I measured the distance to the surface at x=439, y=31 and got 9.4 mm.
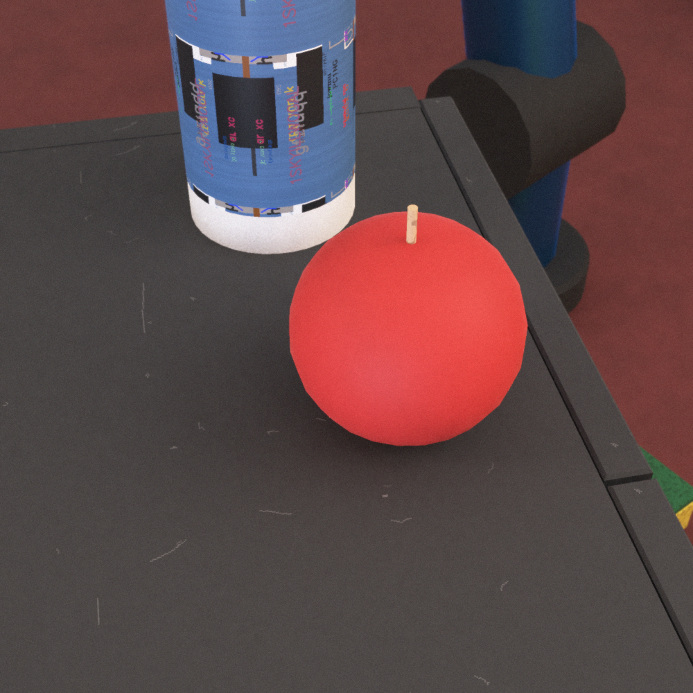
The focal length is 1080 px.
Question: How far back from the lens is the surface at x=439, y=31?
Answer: That 9.4 mm doesn't fit this picture. I'd estimate 1182 mm.

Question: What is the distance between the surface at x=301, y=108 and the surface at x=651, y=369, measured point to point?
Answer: Somewhere around 530 mm.

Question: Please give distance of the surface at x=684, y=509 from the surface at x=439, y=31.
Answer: 691 mm or so.

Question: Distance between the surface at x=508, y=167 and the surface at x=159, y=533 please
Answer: About 505 mm, straight-line.

